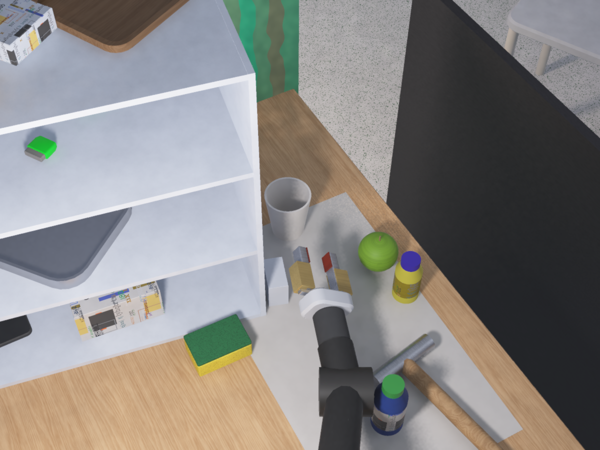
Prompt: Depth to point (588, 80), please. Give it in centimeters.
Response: 278

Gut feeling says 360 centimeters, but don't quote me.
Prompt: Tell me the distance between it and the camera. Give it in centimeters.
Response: 278

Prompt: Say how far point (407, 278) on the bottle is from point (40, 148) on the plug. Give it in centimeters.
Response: 56.8

